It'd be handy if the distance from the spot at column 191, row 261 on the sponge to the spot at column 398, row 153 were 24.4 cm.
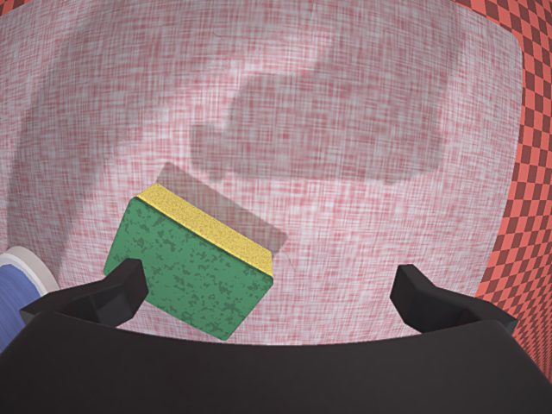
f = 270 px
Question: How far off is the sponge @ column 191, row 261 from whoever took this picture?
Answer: 14.6 cm.

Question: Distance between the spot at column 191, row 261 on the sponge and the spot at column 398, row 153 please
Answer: 15.2 cm.

